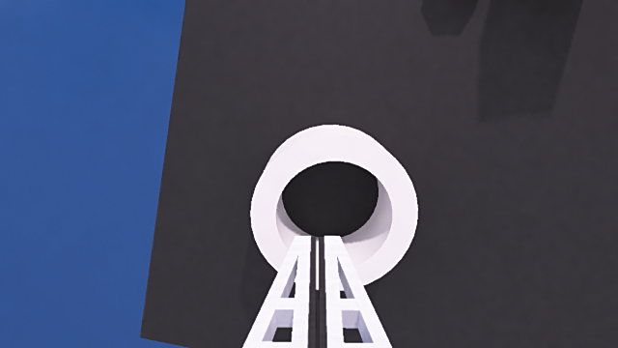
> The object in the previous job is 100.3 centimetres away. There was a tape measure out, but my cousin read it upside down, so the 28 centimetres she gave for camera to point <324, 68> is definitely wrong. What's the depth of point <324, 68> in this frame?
24.6 centimetres
